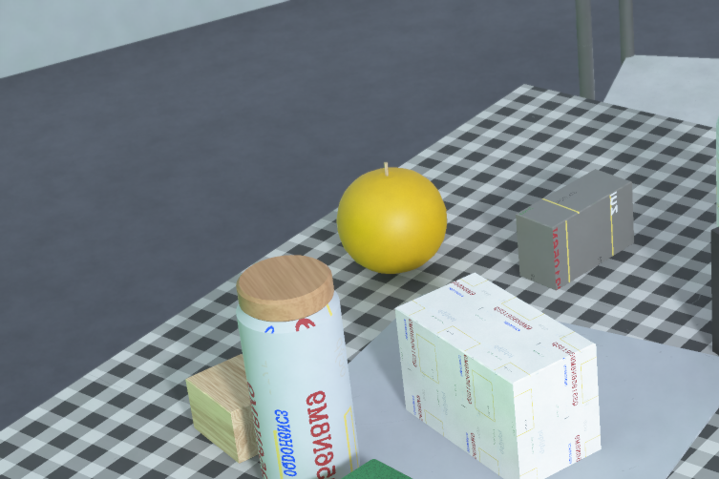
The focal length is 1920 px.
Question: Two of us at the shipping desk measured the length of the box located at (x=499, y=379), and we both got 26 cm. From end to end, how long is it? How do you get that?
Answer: Actual size = 26.0 cm (from the question)
Answer: 26.0 cm
